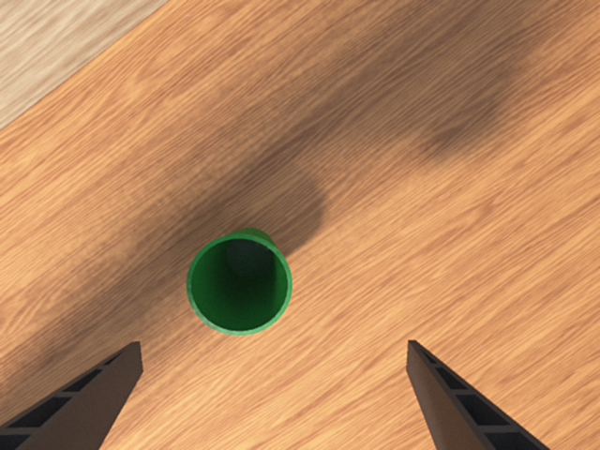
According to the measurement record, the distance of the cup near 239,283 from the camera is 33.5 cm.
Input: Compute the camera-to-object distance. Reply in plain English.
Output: The camera depth at the cup near 239,283 is 33.5 cm.
